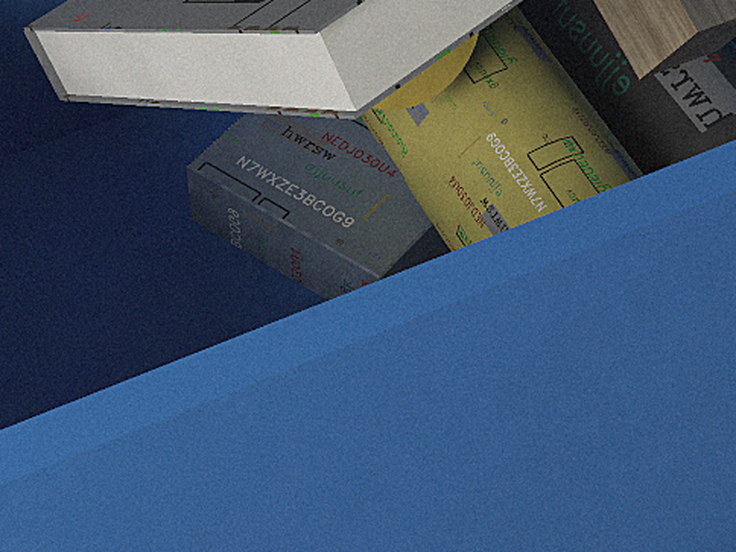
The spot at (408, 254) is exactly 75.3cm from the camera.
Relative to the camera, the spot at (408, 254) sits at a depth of 75.3cm.
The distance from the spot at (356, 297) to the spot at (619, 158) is 22.6cm.
